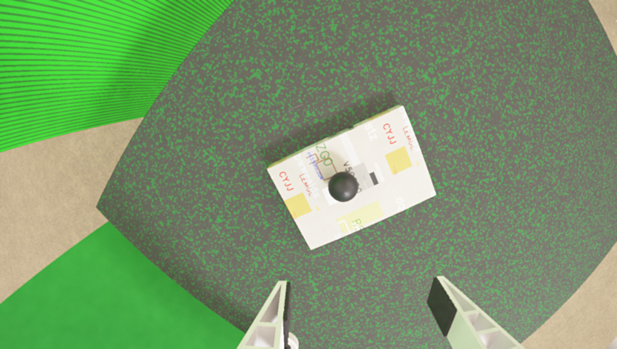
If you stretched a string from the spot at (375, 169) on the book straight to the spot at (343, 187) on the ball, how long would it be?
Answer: 6.2 centimeters.
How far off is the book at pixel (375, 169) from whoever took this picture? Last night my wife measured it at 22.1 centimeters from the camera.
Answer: 22.1 centimeters.
